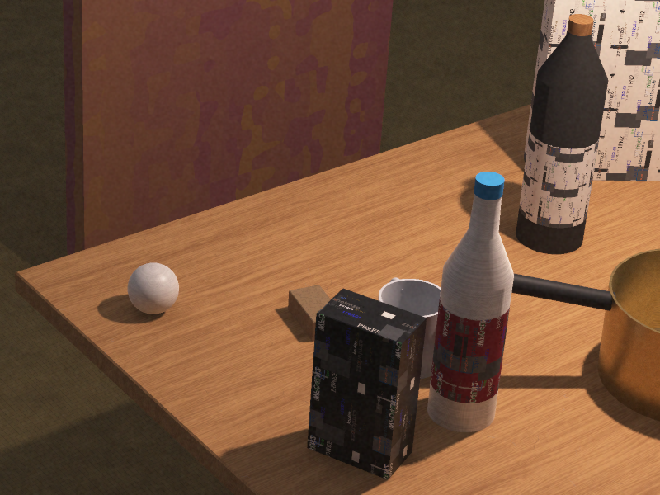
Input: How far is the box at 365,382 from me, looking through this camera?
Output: 1.87 meters
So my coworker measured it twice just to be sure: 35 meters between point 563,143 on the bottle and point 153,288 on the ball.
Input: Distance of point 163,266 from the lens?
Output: 2.14 meters
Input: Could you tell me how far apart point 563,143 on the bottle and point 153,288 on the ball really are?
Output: 35 meters can't be right. It looks like about 0.54 meters.
